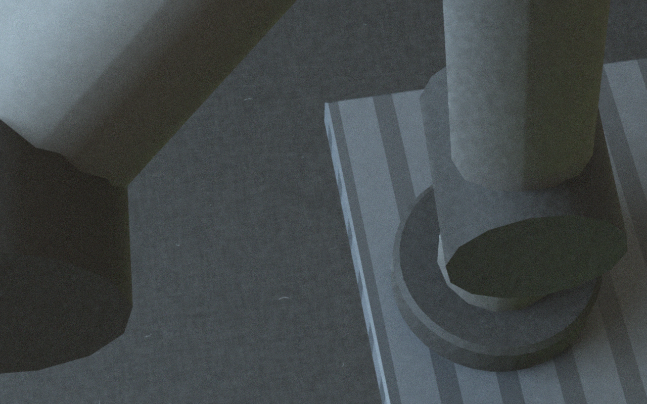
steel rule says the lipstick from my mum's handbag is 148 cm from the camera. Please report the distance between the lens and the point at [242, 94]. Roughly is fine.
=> 196 cm
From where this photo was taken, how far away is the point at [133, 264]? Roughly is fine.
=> 184 cm
